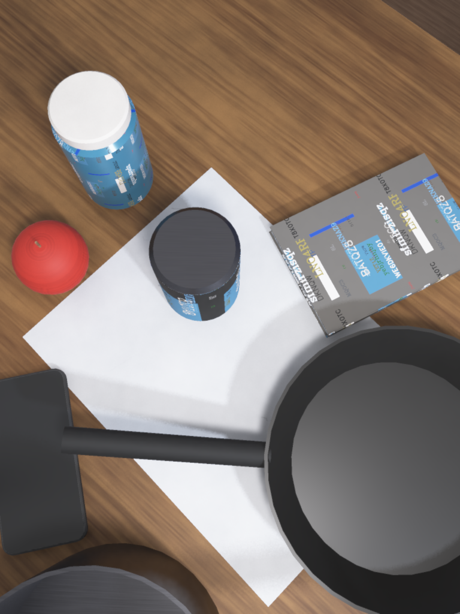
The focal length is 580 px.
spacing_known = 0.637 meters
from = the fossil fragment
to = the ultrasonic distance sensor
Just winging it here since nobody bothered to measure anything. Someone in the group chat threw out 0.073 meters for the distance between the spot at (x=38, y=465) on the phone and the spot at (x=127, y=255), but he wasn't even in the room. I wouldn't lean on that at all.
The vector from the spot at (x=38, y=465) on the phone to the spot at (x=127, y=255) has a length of 0.214 meters.
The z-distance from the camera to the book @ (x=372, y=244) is 0.567 meters.
